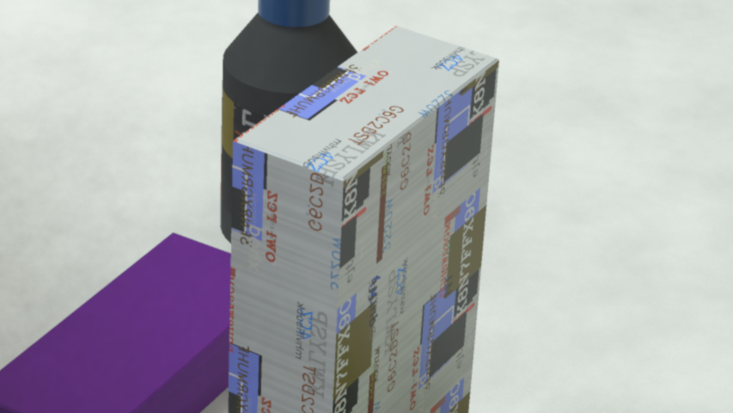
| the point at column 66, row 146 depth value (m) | 1.052 |
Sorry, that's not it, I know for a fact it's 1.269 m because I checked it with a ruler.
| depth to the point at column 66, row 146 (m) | 1.269 |
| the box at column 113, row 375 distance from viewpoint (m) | 1.029 |
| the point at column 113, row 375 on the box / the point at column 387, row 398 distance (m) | 0.16 |
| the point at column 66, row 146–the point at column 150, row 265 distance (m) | 0.184 |
